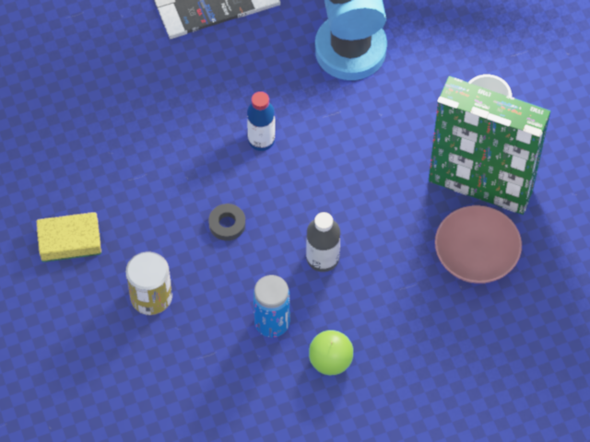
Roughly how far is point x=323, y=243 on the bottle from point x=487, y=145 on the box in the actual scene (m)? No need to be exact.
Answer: 0.3 m
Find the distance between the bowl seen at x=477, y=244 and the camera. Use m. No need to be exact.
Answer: 3.5 m
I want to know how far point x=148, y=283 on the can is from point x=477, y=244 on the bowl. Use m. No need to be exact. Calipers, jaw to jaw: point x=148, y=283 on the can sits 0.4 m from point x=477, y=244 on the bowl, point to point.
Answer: 0.4 m
